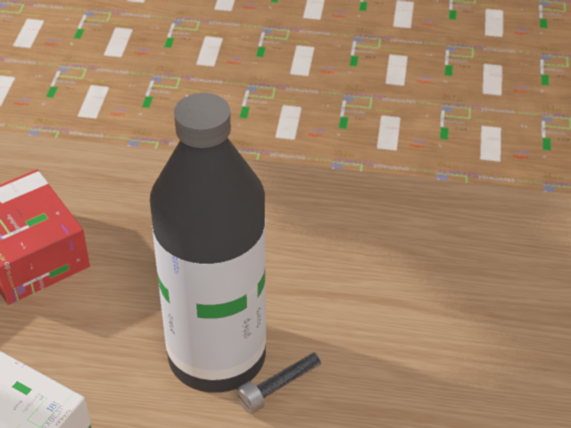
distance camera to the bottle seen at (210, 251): 0.612 meters
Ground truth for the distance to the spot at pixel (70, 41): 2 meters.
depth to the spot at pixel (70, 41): 2 meters
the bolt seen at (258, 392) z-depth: 0.683 meters
